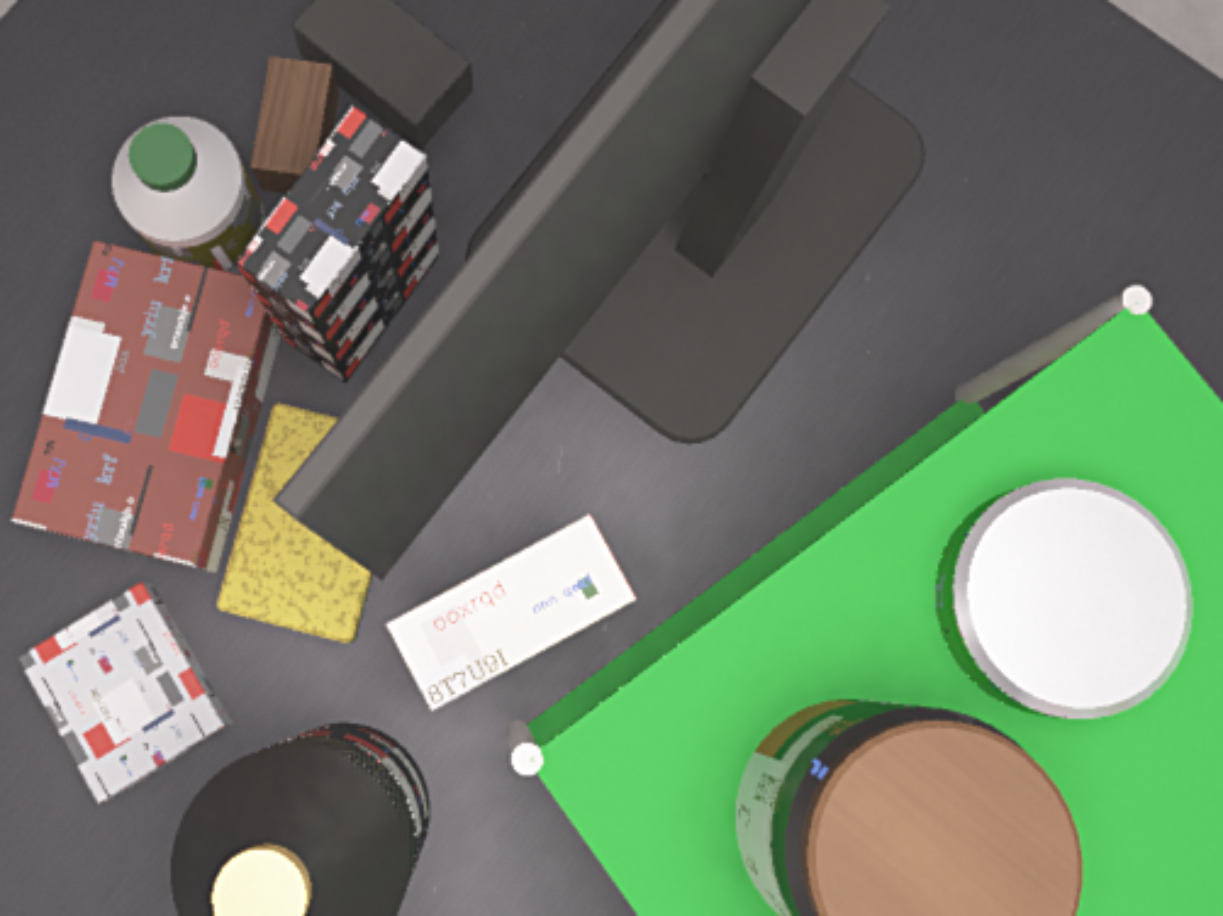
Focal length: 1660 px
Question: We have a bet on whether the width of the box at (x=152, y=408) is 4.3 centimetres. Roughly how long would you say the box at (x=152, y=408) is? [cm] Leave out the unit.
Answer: 14.4

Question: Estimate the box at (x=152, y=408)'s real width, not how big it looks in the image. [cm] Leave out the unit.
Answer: 10.1

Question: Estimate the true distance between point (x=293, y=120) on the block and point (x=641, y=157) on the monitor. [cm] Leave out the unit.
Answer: 38.9

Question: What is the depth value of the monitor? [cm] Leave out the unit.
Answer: 51.6

